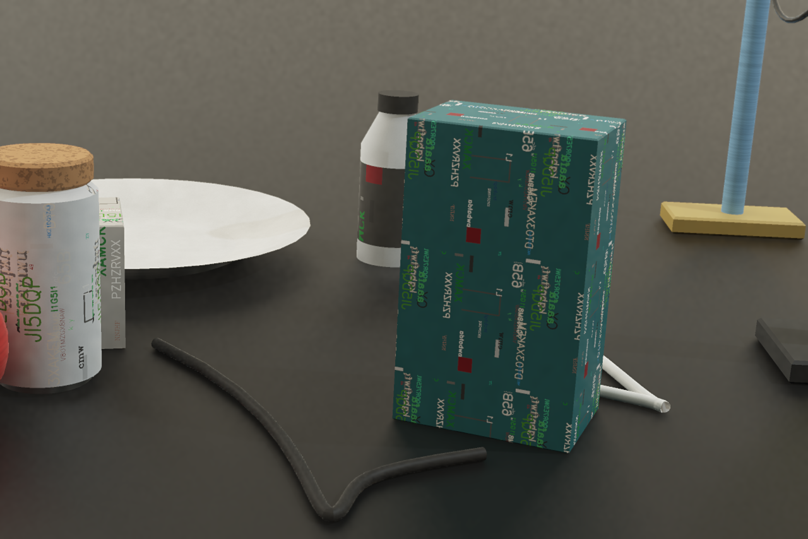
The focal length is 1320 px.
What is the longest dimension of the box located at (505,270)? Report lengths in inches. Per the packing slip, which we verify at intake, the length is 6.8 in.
According to the information above, 6.8 in.
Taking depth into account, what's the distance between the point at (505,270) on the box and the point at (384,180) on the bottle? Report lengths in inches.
Straight line: 12.4 in.
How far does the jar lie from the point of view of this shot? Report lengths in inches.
27.2 in.
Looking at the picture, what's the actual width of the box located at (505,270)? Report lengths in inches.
4.4 in
